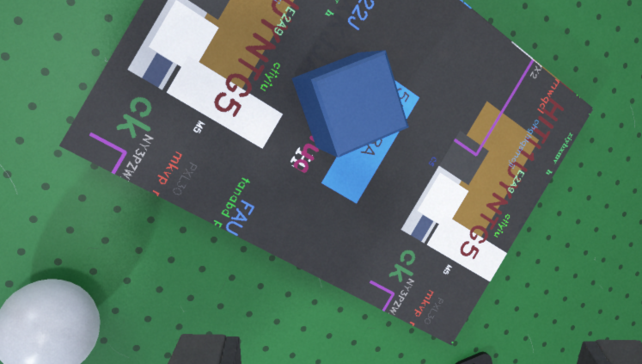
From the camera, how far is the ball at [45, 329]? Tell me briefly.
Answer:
22.3 centimetres.
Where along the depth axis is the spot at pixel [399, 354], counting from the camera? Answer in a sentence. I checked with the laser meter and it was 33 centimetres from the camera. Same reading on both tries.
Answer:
That's 33 centimetres.
